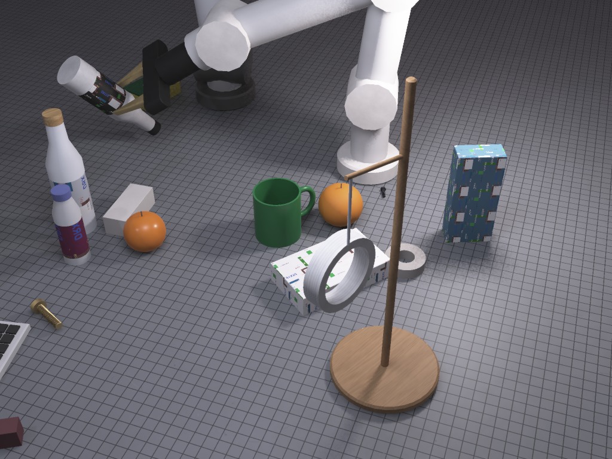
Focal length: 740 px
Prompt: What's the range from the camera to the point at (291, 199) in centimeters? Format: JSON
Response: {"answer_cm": 129.9}

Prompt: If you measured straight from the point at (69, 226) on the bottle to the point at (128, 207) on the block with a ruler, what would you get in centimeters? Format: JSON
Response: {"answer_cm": 13.7}

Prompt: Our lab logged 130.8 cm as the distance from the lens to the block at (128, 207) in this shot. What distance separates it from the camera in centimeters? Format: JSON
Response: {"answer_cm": 130.8}

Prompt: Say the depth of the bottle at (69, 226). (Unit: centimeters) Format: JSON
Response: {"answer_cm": 119.3}

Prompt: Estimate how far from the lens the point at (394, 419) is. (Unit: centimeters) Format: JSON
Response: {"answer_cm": 99.8}

